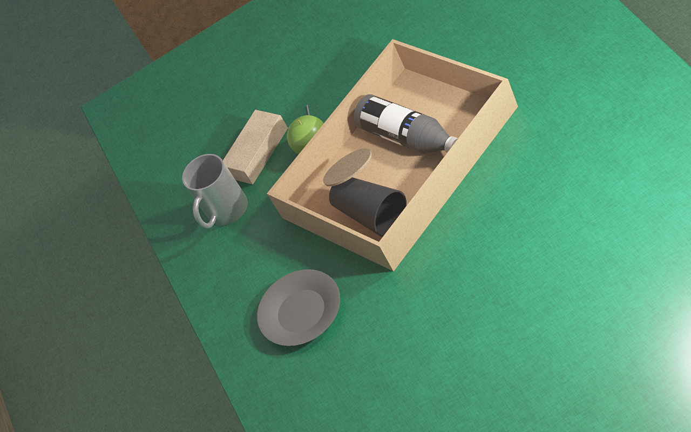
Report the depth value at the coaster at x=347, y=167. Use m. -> The scene depth at the coaster at x=347, y=167 is 2.27 m.
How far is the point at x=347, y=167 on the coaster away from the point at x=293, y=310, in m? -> A straight line from the point at x=347, y=167 on the coaster to the point at x=293, y=310 would be 0.26 m long.
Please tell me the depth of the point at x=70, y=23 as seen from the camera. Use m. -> Measured from the camera, the point at x=70, y=23 is 4.38 m away.
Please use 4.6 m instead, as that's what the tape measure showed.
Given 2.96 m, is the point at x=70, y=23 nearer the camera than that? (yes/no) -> No.
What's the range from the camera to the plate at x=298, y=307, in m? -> The plate at x=298, y=307 sits 2.34 m from the camera.
